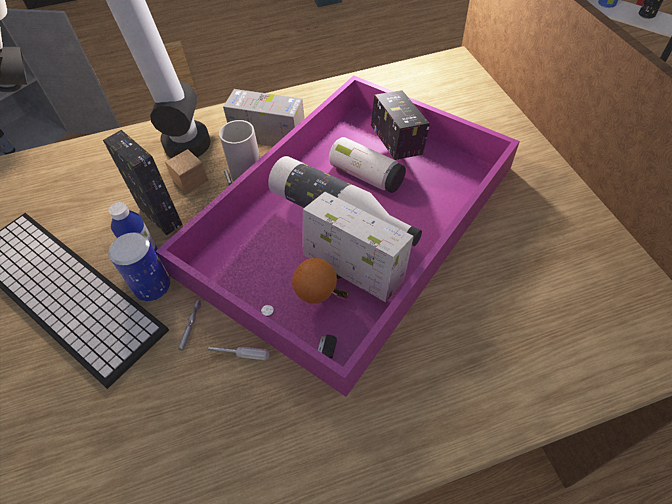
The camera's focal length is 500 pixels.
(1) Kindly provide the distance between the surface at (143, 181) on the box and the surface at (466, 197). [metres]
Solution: 0.61 meters
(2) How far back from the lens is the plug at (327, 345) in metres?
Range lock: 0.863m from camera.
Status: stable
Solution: 0.863 meters
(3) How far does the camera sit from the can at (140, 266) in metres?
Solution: 0.855 meters
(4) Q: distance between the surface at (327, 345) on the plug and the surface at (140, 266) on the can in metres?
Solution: 0.345 meters
